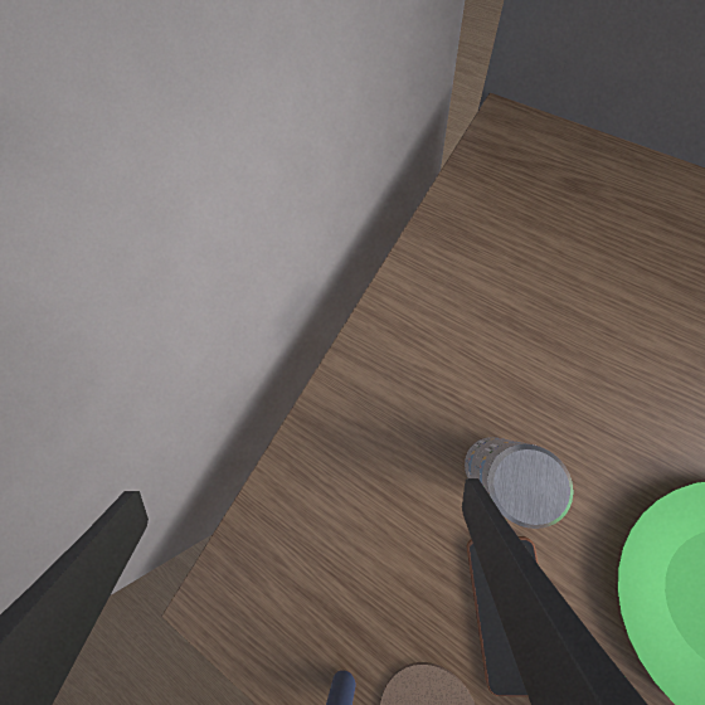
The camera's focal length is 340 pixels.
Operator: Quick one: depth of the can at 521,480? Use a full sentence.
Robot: The camera depth at the can at 521,480 is 28 centimetres.
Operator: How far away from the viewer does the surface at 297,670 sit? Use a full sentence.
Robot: The surface at 297,670 sits 38.7 centimetres from the camera.
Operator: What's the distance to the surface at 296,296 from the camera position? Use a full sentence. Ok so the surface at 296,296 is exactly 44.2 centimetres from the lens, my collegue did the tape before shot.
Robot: The camera sees the surface at 296,296 at a depth of 44.2 centimetres.
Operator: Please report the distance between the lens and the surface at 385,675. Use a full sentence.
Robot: The camera is separated from the surface at 385,675 by 37.3 centimetres.
